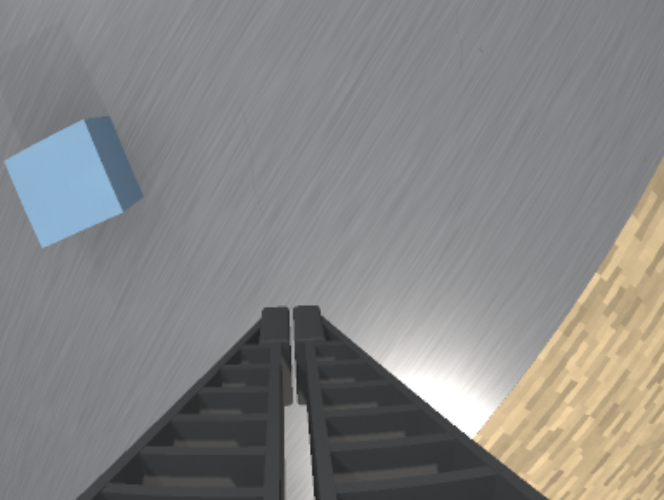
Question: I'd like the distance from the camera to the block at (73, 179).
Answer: Around 200 mm.

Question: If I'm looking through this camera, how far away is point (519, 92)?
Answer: Around 245 mm.

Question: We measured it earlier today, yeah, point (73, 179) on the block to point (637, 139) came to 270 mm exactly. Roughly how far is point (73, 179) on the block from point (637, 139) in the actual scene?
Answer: 270 mm.

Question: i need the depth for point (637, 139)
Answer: Around 237 mm.

